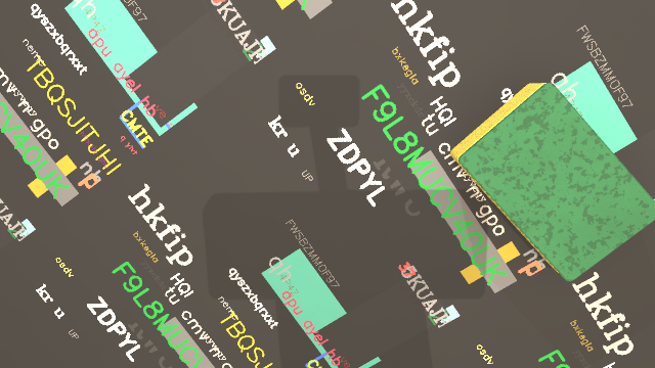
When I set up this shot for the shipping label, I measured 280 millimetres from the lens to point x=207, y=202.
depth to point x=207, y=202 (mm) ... 280
